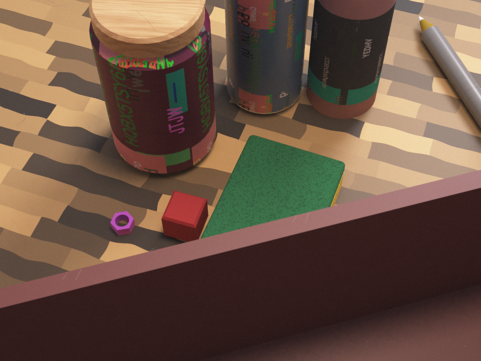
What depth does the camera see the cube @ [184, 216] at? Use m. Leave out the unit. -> 0.471
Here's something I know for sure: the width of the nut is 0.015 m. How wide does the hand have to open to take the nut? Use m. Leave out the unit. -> 0.015
